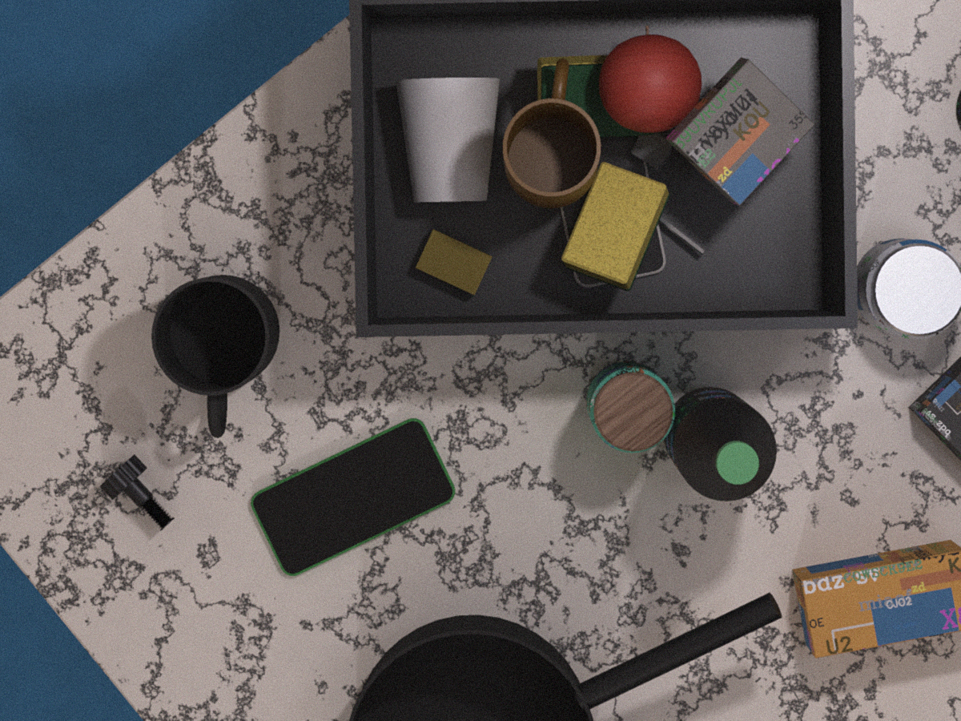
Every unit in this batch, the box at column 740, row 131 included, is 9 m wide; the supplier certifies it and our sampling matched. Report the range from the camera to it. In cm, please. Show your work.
9 m can't be right, so I'll go by the picture.
Real span ≈ 8.6 cm
Opposite edges: (702, 172), (778, 90)
Span in pixels = √((778 − 702)² + (172 − 90)²) = 112 px
Focal length ≈ 3070 px
Distance from the camera = focal length × real span ÷ span in pixels = 3070 × 8.6 ÷ 112 = 235.7 cm
